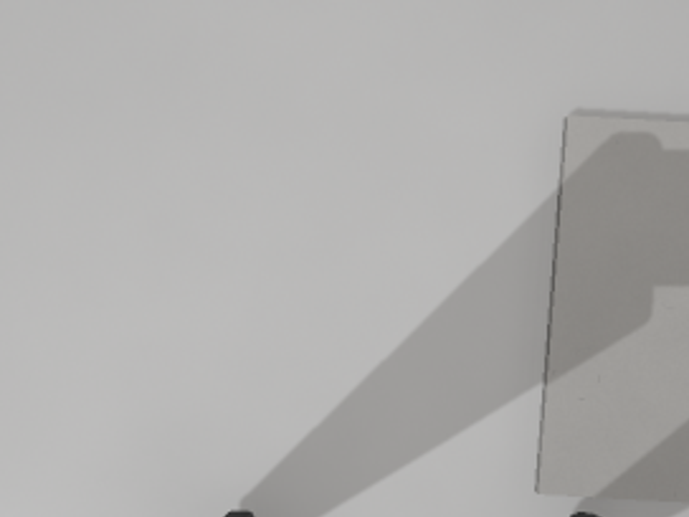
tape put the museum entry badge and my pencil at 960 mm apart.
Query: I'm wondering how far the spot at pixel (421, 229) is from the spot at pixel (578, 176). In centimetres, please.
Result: 3.2 cm
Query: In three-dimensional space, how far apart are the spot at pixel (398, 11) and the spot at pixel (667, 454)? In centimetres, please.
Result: 10.4 cm
